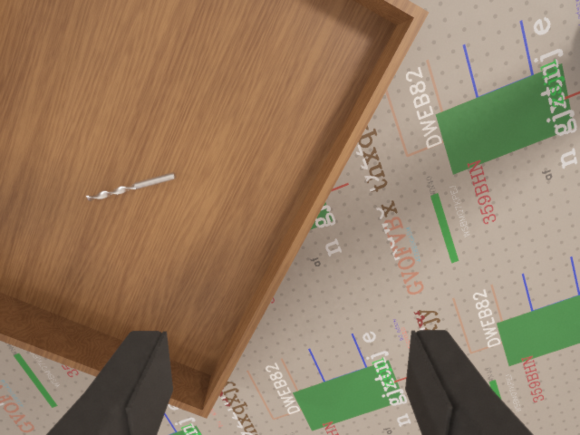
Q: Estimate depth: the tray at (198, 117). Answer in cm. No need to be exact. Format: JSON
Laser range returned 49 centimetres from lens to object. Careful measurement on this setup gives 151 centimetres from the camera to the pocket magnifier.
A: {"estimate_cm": 49}
